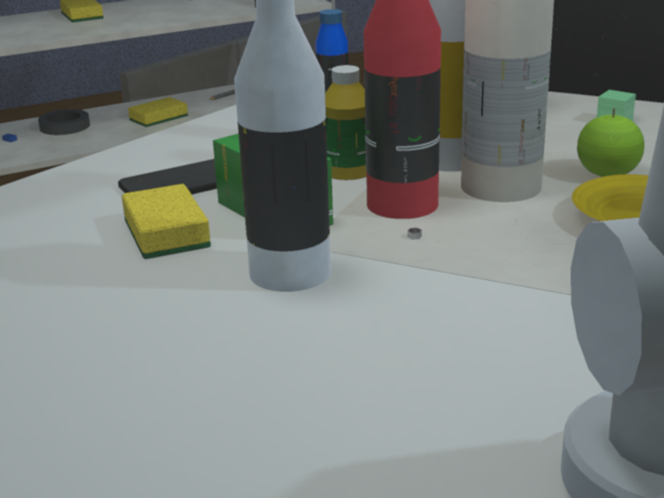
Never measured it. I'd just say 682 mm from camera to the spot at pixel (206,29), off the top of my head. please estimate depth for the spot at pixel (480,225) 1002 mm
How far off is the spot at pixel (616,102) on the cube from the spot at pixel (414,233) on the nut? 420 mm
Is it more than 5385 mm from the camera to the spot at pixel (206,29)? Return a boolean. false
